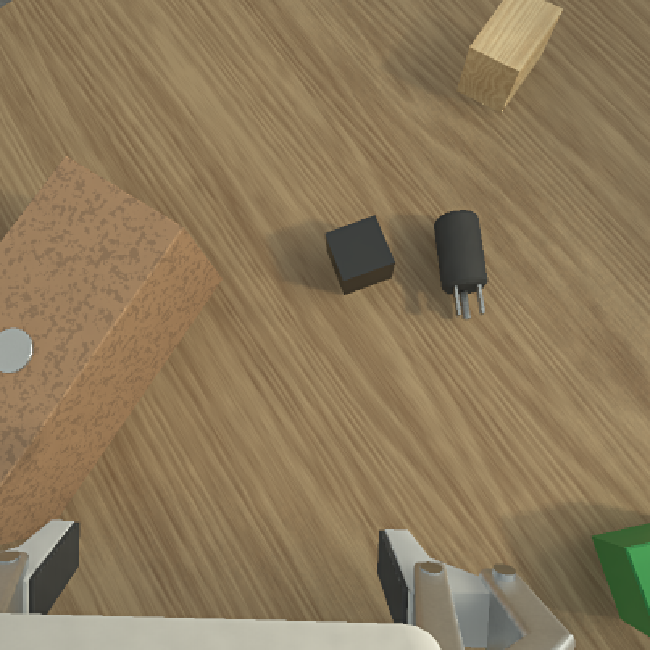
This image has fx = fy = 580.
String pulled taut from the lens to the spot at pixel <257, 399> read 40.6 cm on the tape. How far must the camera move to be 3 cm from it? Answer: 37.6 cm
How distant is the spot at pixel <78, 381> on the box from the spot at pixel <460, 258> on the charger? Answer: 25 cm
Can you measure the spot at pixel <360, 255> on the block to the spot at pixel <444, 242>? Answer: 5.8 cm
